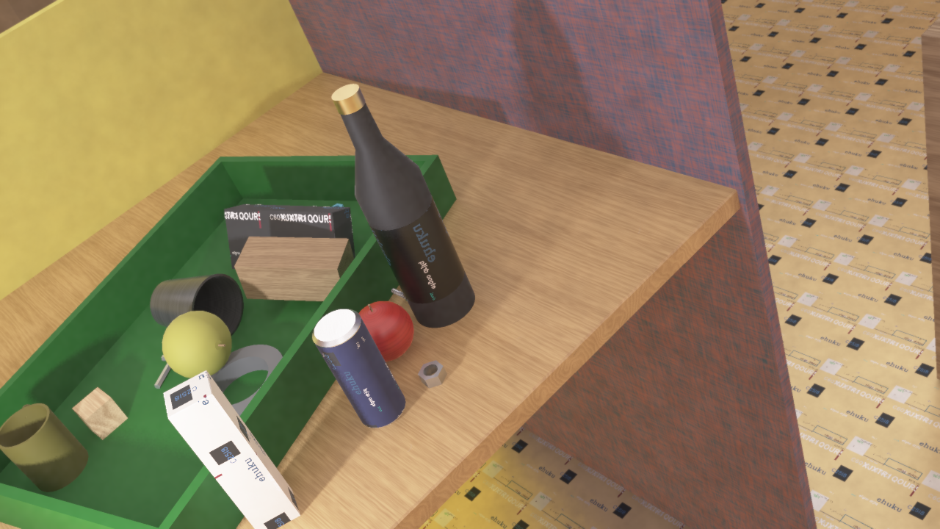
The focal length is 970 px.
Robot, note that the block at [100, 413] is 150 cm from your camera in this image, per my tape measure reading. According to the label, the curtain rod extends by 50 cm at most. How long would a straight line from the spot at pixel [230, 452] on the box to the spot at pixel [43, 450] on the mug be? 41.8 cm
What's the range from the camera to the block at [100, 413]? 150 cm
